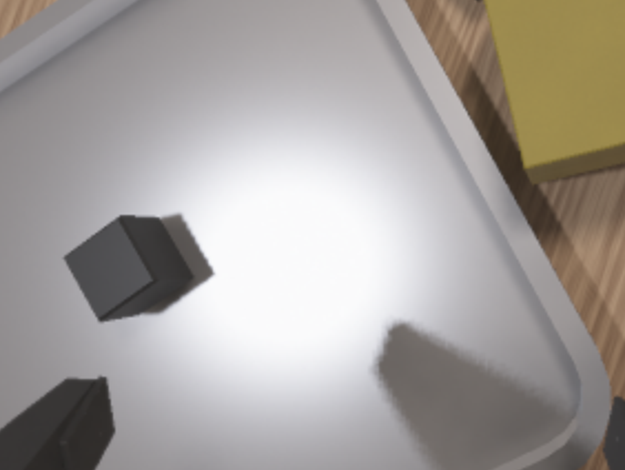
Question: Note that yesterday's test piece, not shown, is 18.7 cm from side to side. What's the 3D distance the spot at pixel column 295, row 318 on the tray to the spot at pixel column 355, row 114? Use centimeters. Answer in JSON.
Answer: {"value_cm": 7.1}

